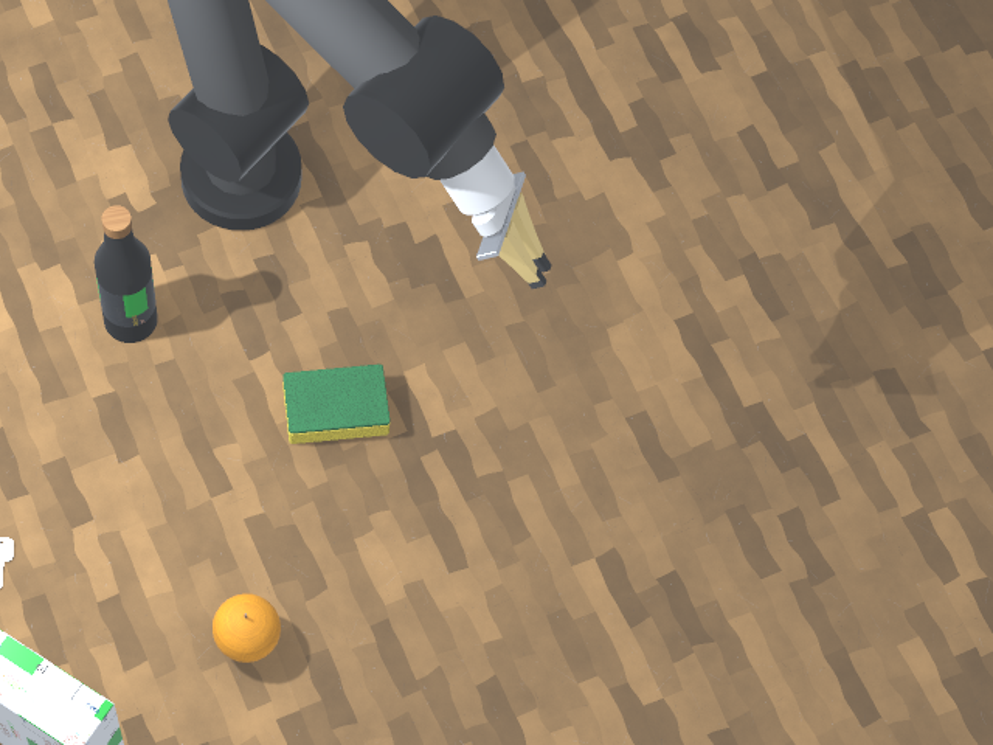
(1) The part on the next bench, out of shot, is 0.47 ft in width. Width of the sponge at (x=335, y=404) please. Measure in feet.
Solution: 0.4
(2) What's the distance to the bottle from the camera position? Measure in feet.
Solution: 7.9
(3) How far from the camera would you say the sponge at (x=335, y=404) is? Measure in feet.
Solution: 8.2
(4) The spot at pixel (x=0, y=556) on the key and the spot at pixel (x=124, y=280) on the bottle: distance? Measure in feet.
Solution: 1.1
